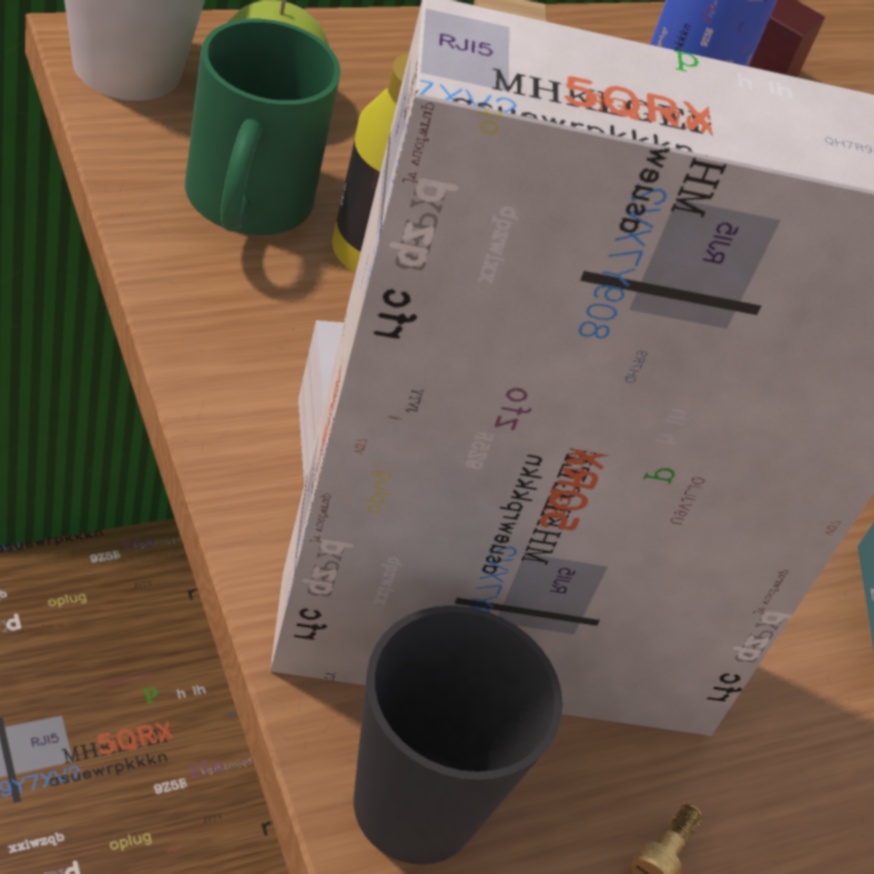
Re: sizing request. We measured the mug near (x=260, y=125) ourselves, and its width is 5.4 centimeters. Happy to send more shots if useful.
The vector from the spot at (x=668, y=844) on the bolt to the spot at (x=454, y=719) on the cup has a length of 8.1 centimeters.
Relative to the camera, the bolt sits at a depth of 50.6 centimeters.
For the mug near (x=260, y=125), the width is 5.4 centimeters.
